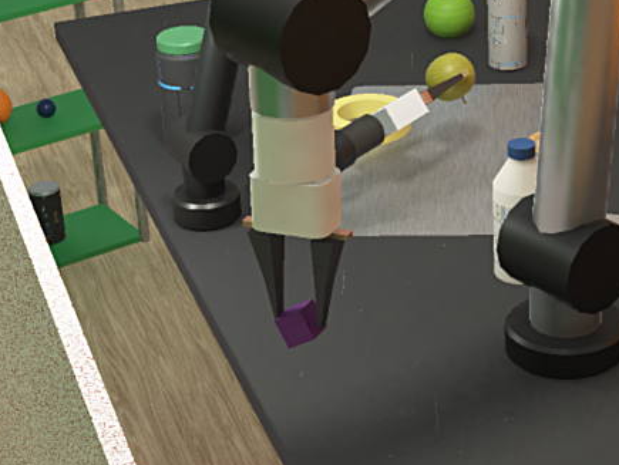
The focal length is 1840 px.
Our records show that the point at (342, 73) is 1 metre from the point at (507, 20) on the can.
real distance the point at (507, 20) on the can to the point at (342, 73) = 1 metre
